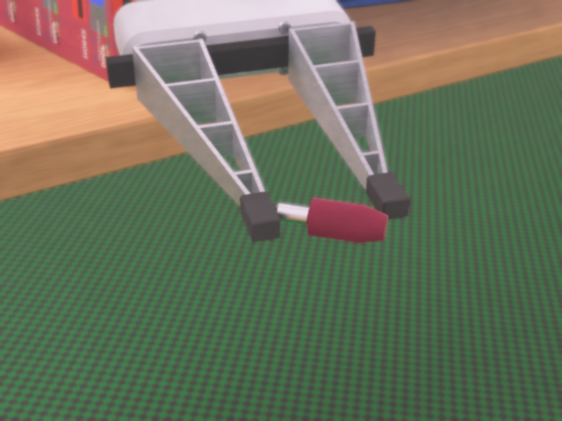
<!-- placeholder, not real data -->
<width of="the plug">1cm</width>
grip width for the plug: 1.1cm
